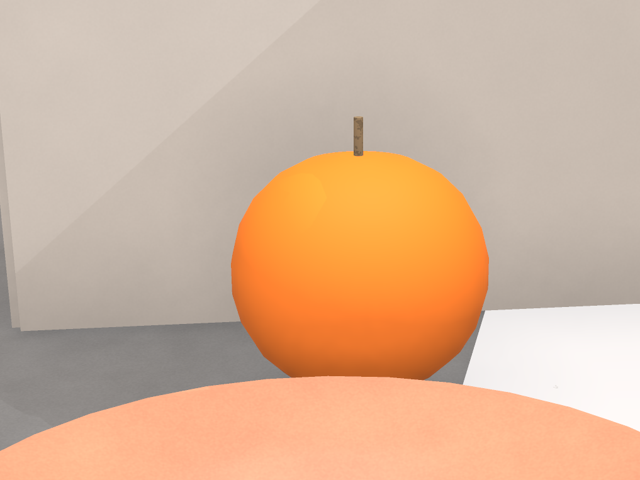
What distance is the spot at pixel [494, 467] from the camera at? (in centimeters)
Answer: around 25.4 cm
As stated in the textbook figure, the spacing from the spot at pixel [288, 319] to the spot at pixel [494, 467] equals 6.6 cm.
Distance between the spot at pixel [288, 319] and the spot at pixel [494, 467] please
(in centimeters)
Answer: 6.6 cm
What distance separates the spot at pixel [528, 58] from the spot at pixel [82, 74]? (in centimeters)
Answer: around 13.4 cm
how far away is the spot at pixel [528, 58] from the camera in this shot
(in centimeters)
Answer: around 35.7 cm
